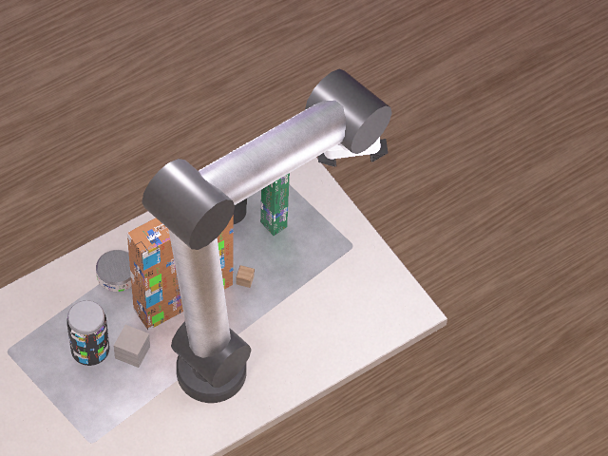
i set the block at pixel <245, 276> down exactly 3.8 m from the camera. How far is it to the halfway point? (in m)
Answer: 1.9
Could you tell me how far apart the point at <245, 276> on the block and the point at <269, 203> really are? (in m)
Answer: 0.16
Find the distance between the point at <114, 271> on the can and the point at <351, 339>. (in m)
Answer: 0.5
